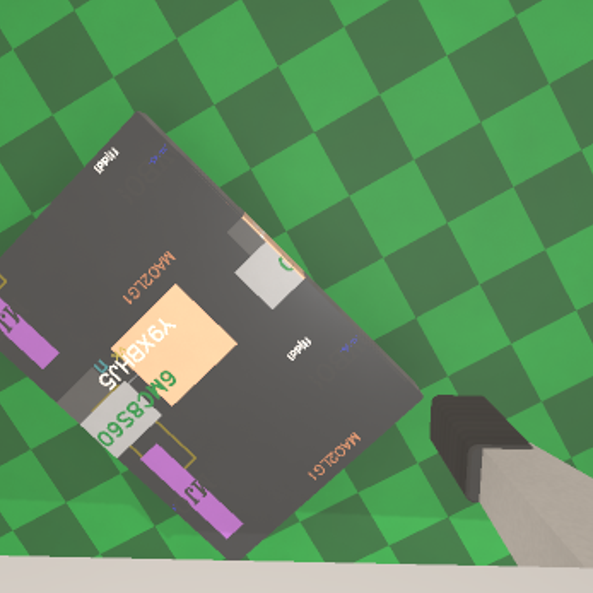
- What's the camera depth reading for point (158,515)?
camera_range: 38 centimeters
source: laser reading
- 38 centimeters.
